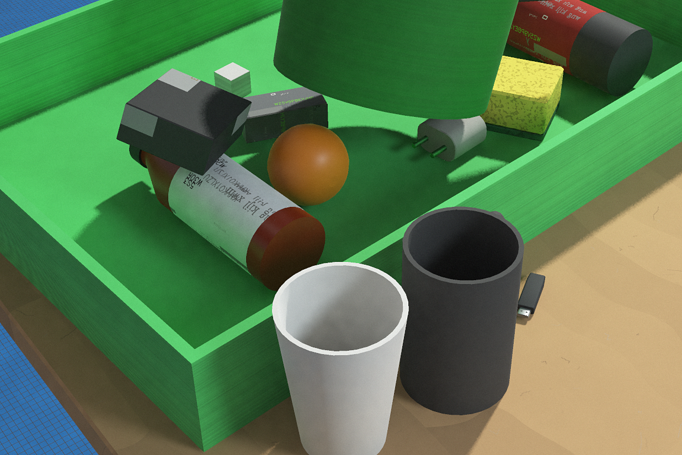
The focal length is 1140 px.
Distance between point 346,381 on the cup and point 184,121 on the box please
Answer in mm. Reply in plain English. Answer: The 3D distance between point 346,381 on the cup and point 184,121 on the box comes to 254 mm.
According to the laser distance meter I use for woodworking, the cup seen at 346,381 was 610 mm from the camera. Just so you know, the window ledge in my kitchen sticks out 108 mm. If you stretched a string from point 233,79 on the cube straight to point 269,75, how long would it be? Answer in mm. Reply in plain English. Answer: A straight line from point 233,79 on the cube to point 269,75 would be 53 mm long.
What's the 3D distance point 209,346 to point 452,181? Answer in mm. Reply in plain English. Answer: The straight-line distance between point 209,346 and point 452,181 is 304 mm.
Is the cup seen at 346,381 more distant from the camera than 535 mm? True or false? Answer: true
